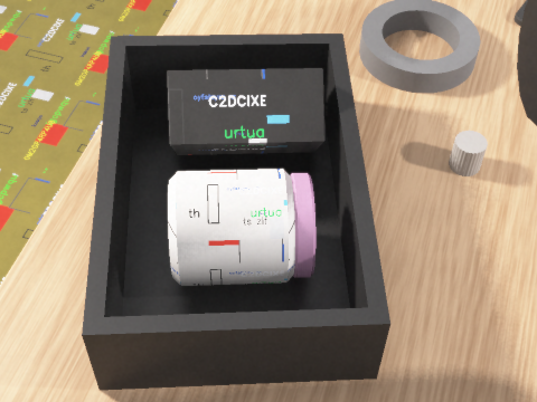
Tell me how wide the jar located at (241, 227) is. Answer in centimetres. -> 10.3 cm.
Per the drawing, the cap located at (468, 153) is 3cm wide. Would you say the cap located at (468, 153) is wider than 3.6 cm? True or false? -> False.
